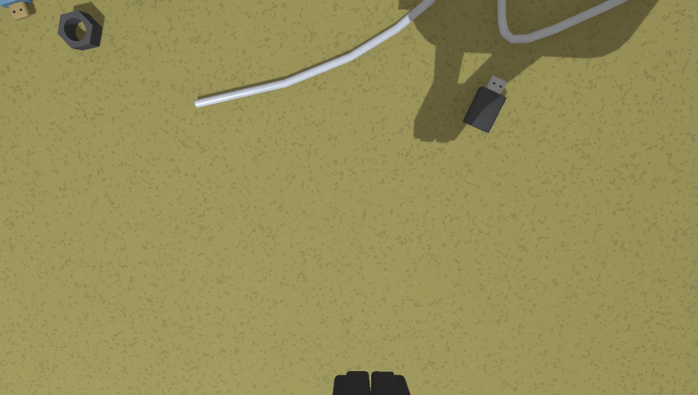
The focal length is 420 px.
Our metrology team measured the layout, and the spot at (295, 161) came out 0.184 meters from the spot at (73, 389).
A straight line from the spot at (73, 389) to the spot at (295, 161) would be 0.184 meters long.
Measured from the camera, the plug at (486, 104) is 0.191 meters away.
